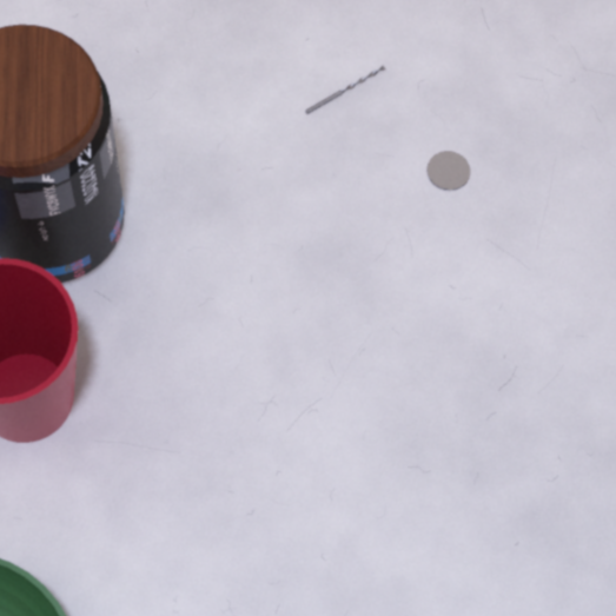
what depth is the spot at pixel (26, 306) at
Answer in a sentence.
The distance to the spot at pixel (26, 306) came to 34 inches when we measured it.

The spot at pixel (26, 306) is at a depth of 34 inches.

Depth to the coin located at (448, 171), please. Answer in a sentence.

The camera is separated from the coin located at (448, 171) by 38.8 inches.

